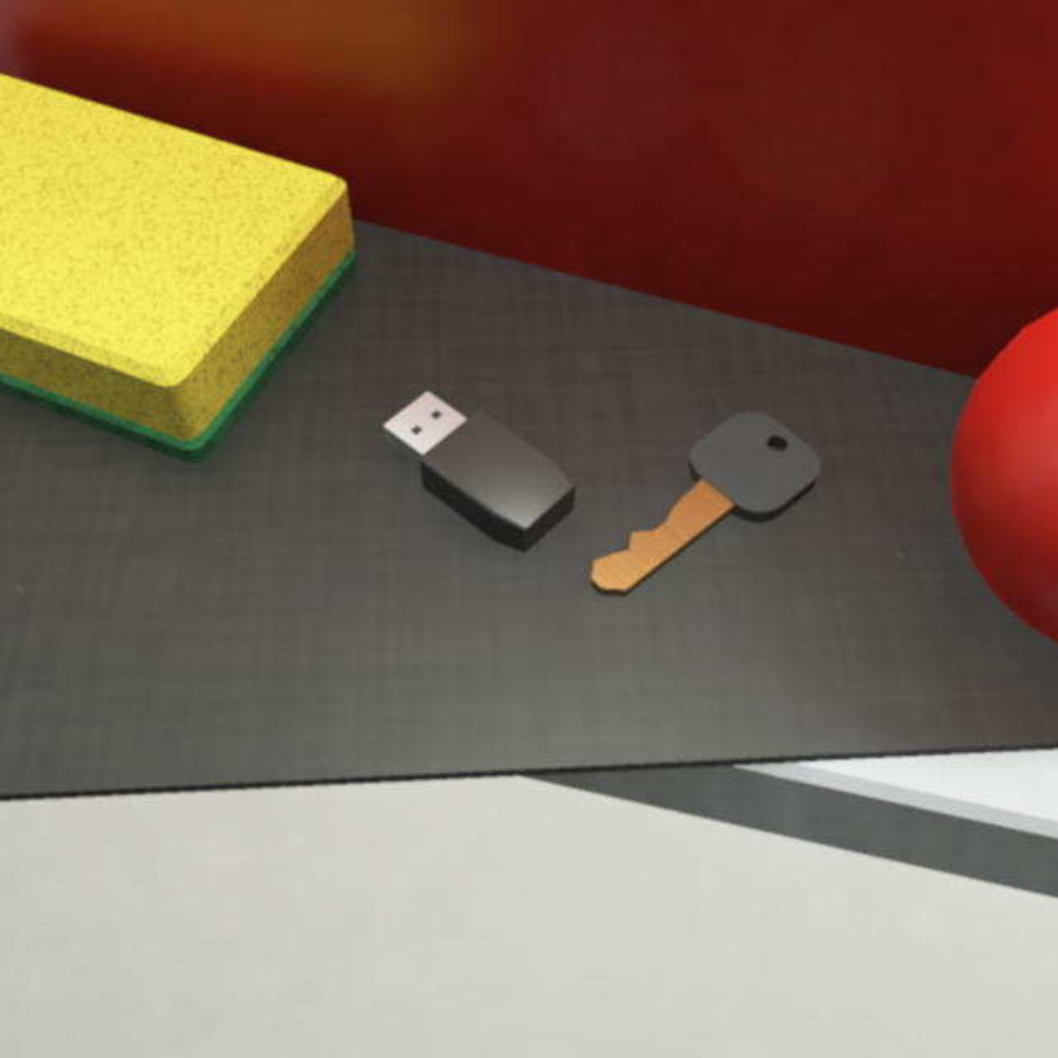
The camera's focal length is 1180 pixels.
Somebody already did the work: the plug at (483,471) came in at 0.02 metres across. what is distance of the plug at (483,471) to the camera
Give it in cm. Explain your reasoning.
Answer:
True size ≈ 2.0 cm (as stated)
Edges: (449, 507), (507, 429)
Size in the image = √((507 − 449)² + (507 − 429)²) = 97 px
Depth = focal length × true size ÷ size in the image = 1180 × 2.0 ÷ 97 = 24.3 cm
